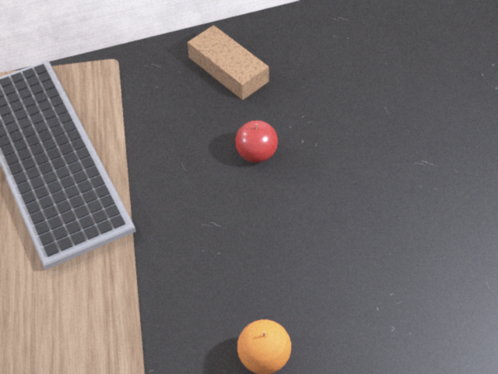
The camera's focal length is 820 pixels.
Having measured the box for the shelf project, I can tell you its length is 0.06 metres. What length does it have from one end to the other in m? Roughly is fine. 0.06
